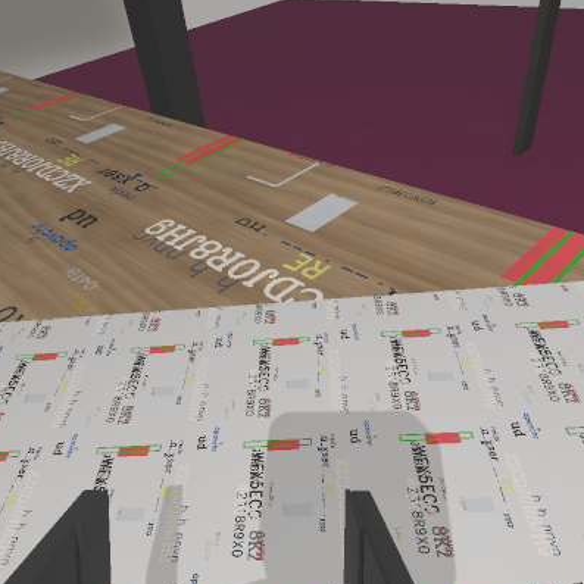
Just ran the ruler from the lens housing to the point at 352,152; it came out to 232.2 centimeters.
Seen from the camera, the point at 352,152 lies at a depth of 232.2 centimeters.
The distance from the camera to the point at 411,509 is 14.2 centimeters.
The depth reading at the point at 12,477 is 16.1 centimeters.
